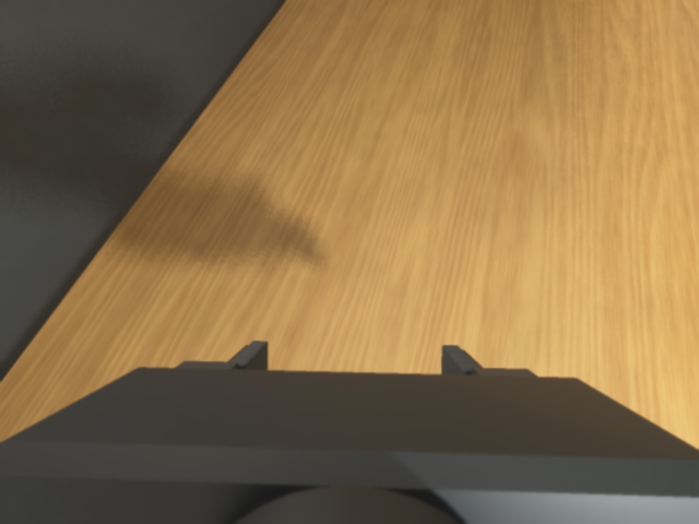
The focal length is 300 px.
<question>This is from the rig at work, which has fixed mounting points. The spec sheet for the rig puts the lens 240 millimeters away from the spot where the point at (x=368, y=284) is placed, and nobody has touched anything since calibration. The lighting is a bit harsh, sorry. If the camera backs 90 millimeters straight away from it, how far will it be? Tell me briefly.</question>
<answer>It works out to 330 millimeters.</answer>
